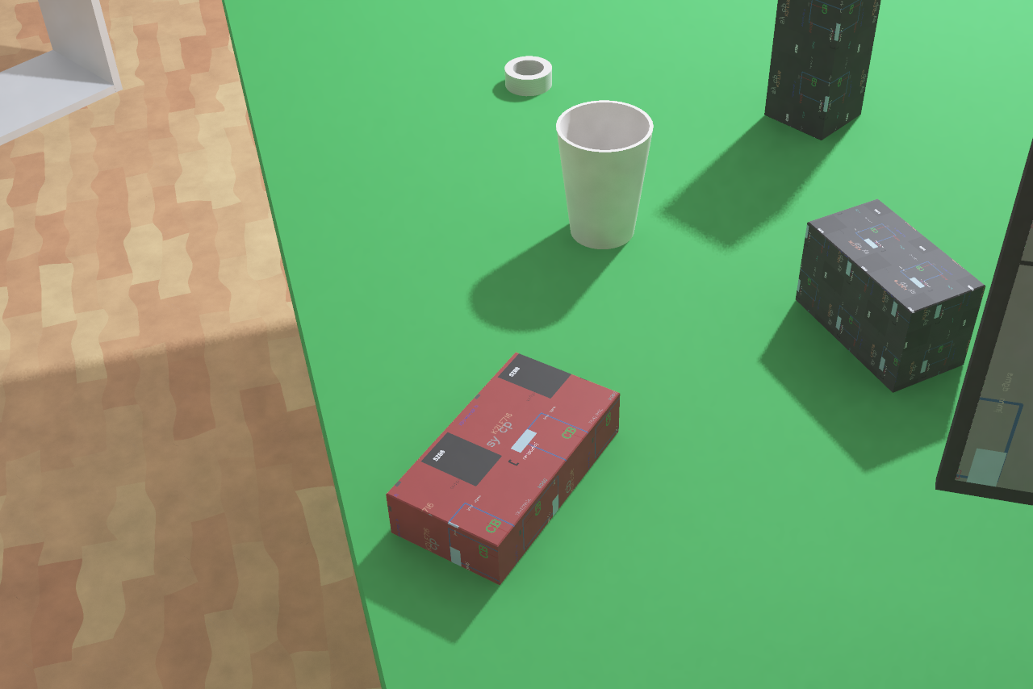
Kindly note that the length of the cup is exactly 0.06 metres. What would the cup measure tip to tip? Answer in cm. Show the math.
Real size: about 6.0 cm (from the question)
So the length is 6.0 cm.
